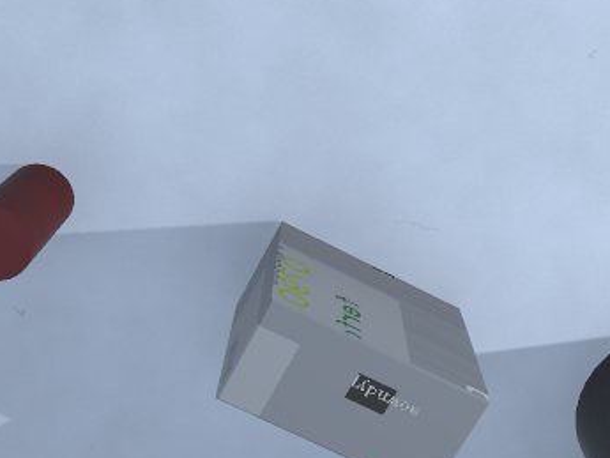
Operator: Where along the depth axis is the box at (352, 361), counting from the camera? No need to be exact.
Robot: Around 25 cm.
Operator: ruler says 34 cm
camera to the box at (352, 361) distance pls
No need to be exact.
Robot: 34 cm.
